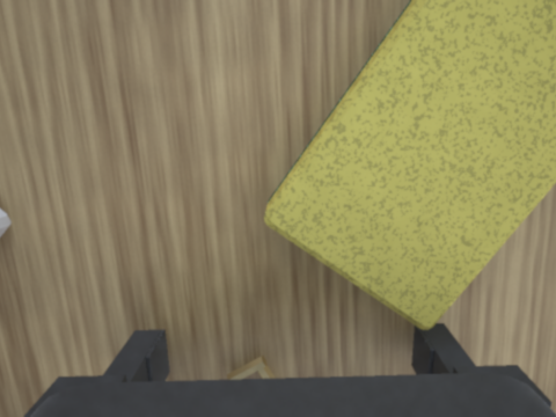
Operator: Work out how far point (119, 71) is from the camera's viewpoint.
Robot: Around 0.12 m
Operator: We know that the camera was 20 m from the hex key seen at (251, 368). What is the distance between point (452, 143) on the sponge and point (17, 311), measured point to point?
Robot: Around 0.17 m
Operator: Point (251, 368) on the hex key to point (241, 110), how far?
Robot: Around 0.1 m
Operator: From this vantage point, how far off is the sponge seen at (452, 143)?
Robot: Around 0.1 m
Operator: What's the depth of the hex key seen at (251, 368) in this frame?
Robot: About 0.14 m, going by the photo. Is 20 m a typo?
